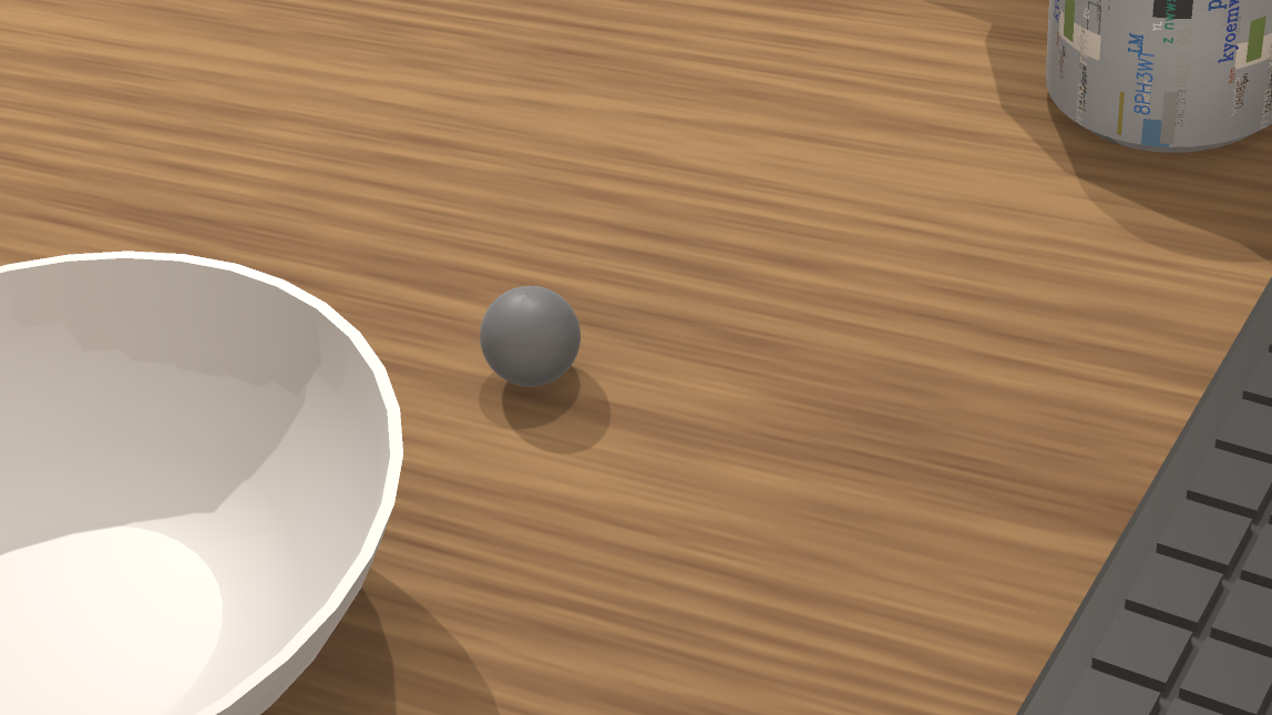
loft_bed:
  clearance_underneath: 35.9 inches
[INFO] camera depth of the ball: 20.9 inches
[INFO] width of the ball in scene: 1 inch
